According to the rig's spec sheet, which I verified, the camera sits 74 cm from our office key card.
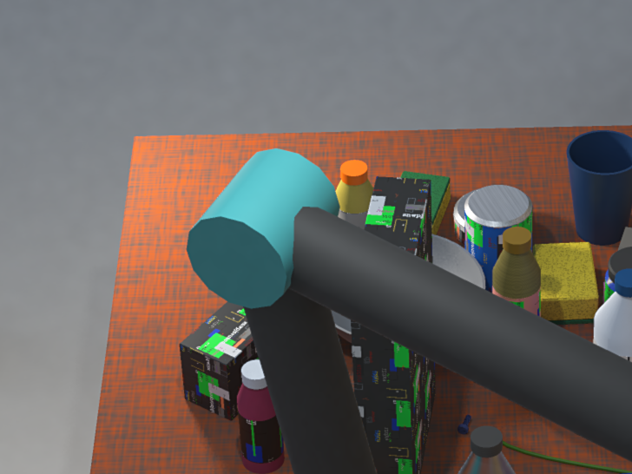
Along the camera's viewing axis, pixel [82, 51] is 458 cm out.
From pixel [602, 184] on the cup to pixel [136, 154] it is 59 cm.
